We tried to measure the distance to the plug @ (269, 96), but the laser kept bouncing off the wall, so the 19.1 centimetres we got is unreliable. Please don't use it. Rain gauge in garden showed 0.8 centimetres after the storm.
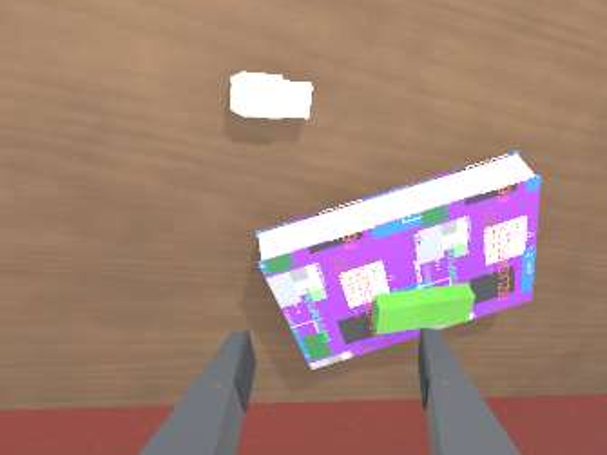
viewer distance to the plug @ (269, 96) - 26.4 centimetres
